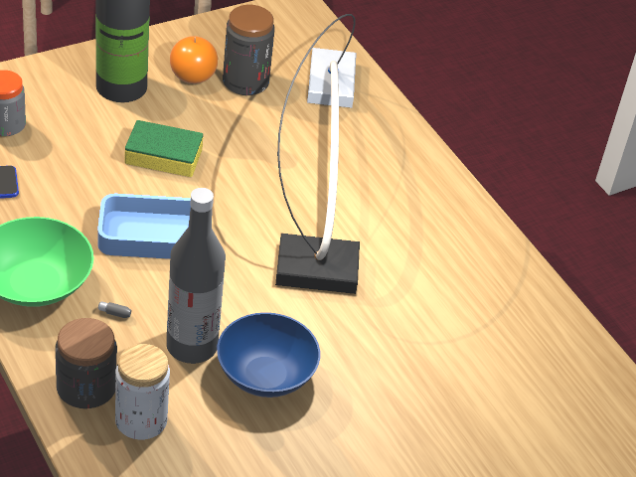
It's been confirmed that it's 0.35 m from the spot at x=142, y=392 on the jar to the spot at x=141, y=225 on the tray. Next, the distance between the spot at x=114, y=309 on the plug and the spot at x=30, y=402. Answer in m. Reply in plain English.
It comes to 0.16 m.
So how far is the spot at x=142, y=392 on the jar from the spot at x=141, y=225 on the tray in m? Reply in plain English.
I get 0.35 m.
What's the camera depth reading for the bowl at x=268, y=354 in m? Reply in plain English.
1.79 m.
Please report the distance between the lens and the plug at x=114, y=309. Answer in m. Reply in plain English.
Depth: 1.8 m.
